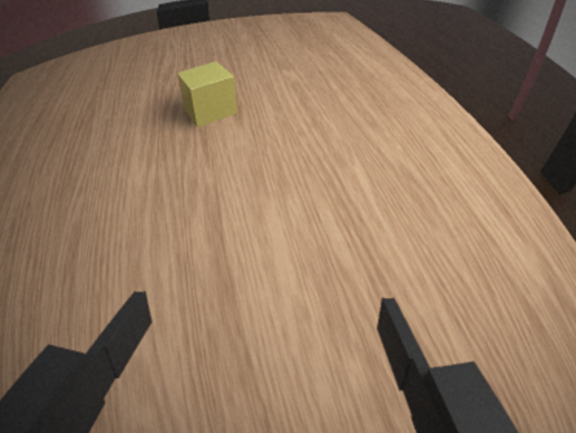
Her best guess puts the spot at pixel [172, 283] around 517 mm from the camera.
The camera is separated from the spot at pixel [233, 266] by 269 mm.
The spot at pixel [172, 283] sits 257 mm from the camera.
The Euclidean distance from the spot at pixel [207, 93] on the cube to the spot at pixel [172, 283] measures 225 mm.
